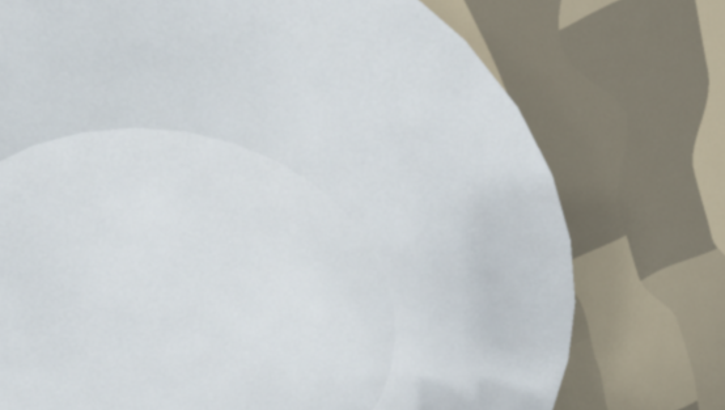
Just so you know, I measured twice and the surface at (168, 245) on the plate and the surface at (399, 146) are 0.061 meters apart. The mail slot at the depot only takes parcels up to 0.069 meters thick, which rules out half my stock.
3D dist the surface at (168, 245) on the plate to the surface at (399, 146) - 0.061 meters
